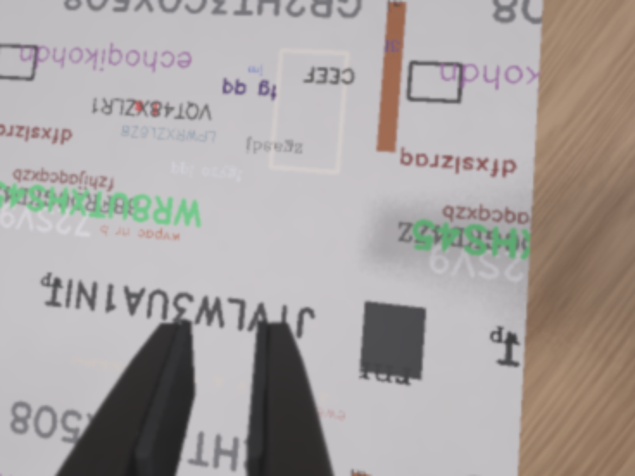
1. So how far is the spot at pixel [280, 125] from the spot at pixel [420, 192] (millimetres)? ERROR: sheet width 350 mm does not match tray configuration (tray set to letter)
About 52 mm apart.
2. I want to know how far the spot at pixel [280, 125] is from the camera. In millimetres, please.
The camera is 167 mm from the spot at pixel [280, 125].
